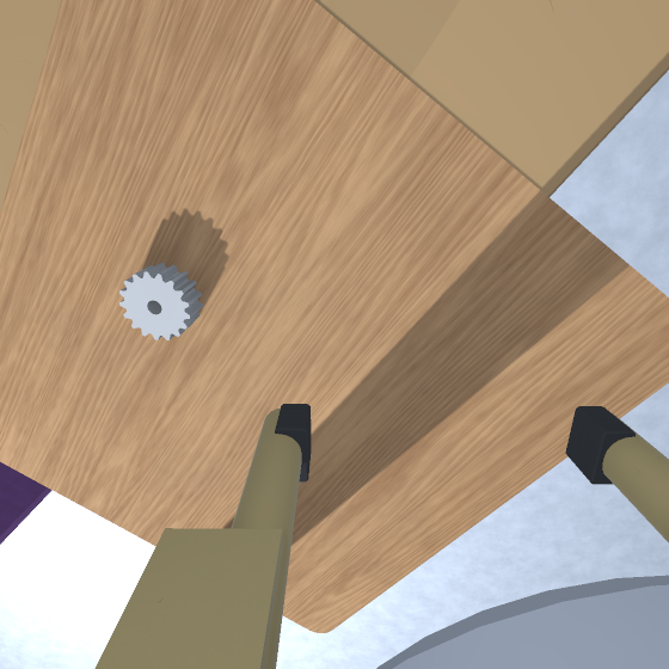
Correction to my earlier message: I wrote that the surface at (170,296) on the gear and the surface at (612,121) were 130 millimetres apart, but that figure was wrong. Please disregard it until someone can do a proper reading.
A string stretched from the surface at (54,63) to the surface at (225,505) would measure 348 millimetres.
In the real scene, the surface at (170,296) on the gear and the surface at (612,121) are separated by 274 millimetres, point to point.
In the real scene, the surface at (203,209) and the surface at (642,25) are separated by 252 millimetres, point to point.
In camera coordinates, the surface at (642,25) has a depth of 203 millimetres.
